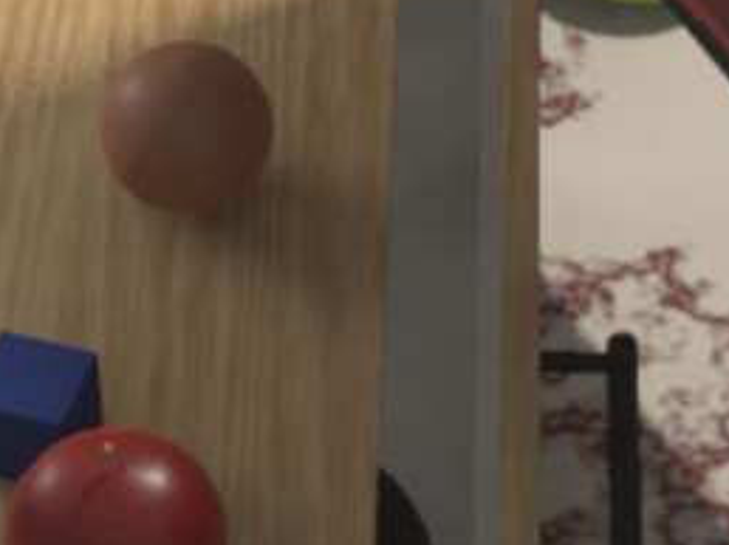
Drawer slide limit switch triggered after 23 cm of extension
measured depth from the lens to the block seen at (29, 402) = 108 cm
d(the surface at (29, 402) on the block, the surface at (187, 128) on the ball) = 11 cm
